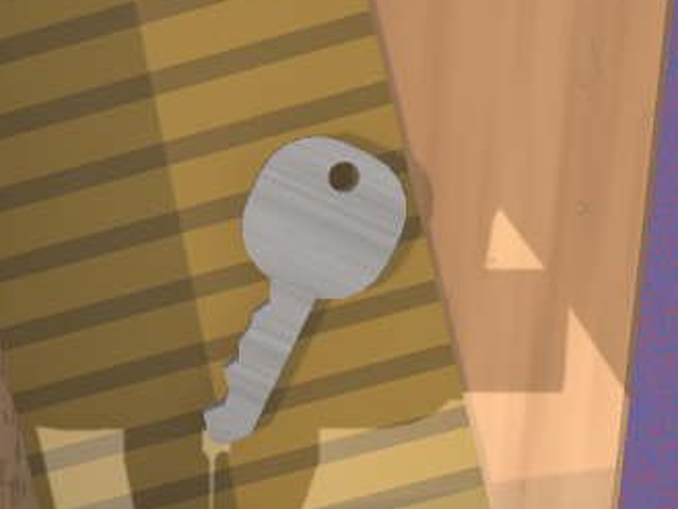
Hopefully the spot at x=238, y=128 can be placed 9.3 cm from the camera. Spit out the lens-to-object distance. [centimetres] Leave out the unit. 10.8
